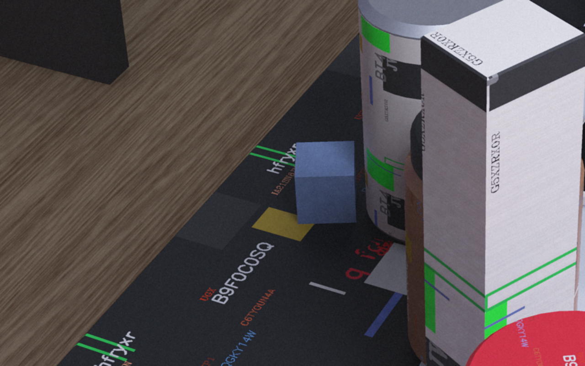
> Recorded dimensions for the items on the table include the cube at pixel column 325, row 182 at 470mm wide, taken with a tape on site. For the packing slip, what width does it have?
It looks closer to 28mm, so I'd double-check that 470mm.
